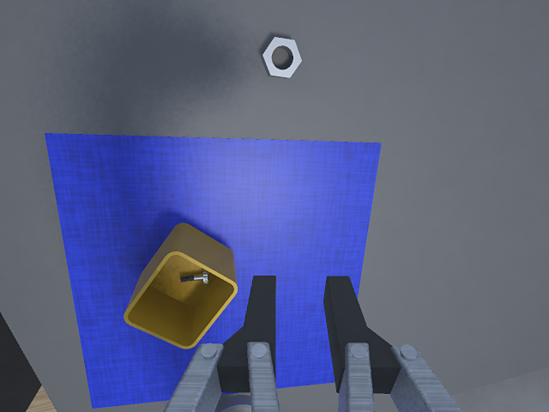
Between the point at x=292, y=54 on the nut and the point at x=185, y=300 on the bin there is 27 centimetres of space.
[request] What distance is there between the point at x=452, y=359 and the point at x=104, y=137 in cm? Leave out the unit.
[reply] 51.9
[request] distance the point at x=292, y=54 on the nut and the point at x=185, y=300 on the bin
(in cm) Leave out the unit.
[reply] 27
